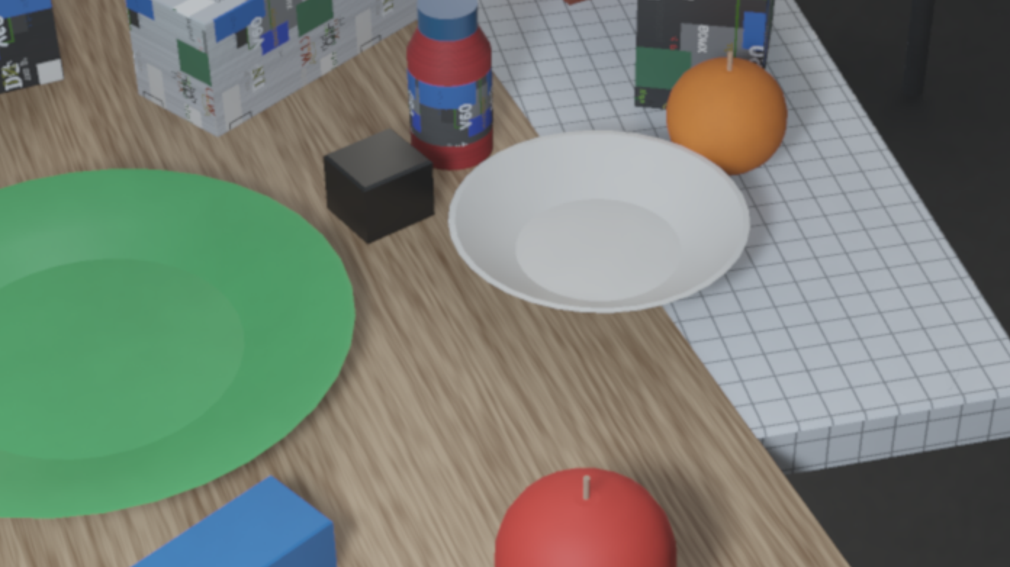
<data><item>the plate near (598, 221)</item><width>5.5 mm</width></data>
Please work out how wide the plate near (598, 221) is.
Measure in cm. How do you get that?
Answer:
5.5 mm can't be right, so I'll go by the picture.
Depth ≈ 99.7 cm
Edge pixels: (449, 221), (749, 221)
Apparent size = 749 − 449 = 300 px
Focal length ≈ 2100 px
Actual size = depth × apparent size ÷ focal length = 99.7 × 300 ÷ 2100 = 14.2 cm
